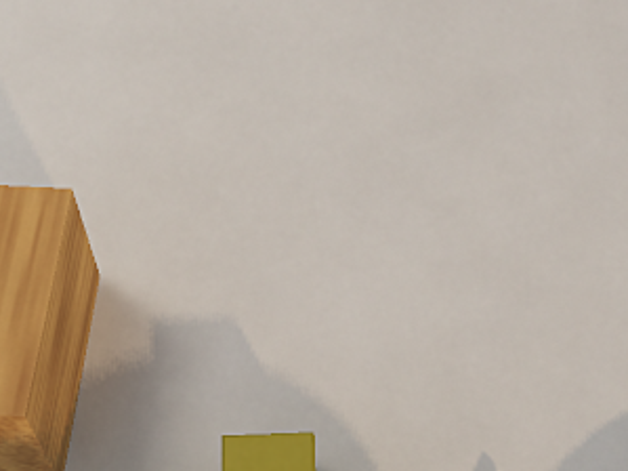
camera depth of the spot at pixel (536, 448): 0.408 m
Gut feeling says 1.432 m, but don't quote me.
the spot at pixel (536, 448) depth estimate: 0.408 m
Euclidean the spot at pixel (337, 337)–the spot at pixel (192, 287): 0.061 m
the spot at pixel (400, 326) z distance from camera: 0.435 m
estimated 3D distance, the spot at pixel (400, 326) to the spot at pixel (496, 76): 0.135 m
